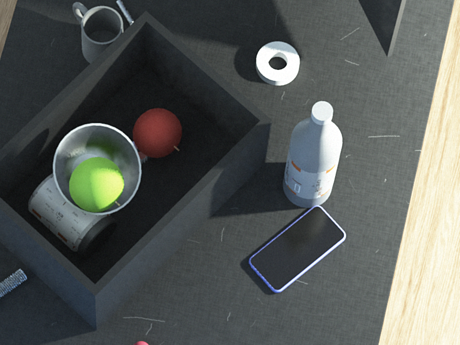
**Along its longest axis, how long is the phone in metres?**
0.15 meters

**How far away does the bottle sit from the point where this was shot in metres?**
3.43 meters

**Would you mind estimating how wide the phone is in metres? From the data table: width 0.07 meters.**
0.07 meters

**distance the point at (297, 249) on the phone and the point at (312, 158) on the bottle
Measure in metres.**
0.2 meters

